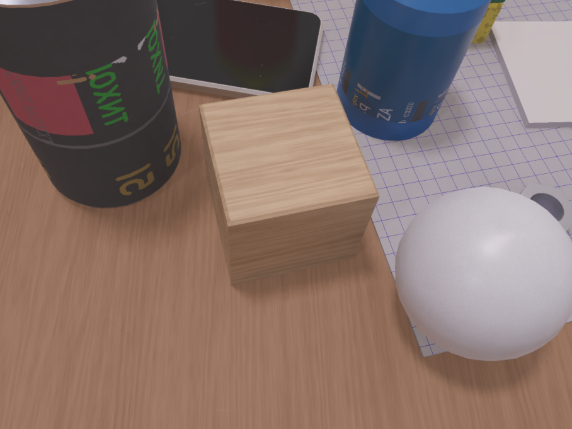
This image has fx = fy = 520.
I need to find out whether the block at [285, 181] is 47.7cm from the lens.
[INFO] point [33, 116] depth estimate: 19cm
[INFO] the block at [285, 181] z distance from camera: 19.4cm
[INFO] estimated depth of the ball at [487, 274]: 17.5cm
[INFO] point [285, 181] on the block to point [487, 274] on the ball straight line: 7.7cm
